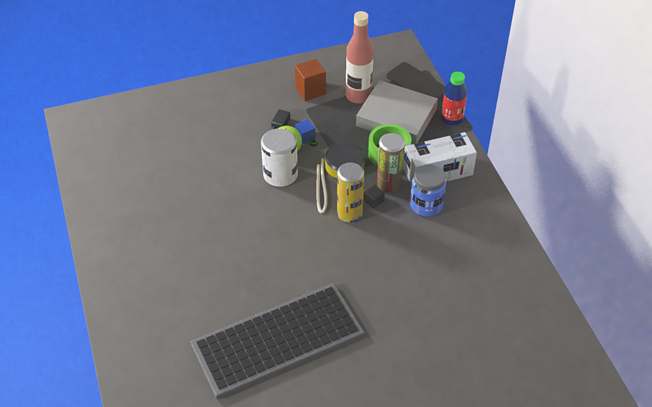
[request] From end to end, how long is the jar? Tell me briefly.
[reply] around 0.11 m
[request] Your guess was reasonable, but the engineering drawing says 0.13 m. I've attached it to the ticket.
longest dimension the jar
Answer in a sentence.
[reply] You said it's 0.13 m.
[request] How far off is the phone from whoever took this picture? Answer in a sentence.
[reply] It's 2.7 m away.
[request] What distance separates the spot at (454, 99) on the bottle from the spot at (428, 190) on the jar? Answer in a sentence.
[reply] It comes to 0.33 m.
